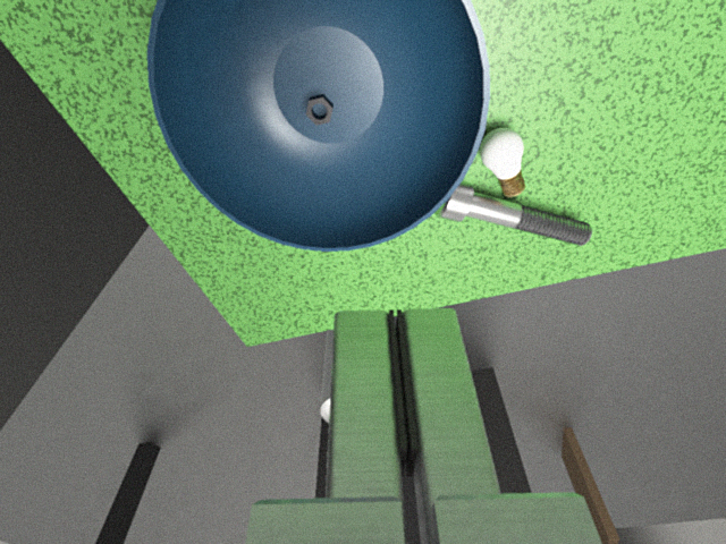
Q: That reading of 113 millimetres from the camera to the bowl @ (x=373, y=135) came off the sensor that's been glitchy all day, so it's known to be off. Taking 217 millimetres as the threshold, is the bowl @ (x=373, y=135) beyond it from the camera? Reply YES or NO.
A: YES
